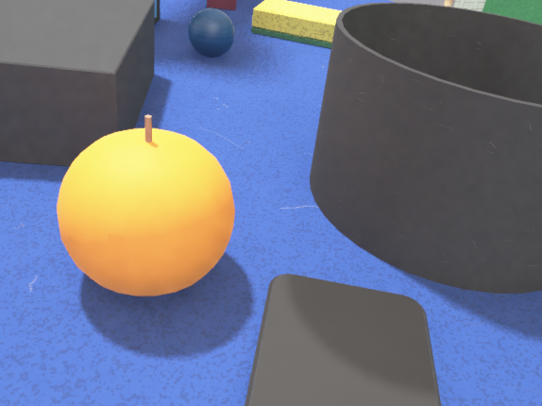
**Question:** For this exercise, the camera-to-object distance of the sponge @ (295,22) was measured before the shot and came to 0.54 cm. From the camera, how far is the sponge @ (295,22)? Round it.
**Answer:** Roughly 0.54 meters. The 0.54 cm figure must have the wrong number or unit.

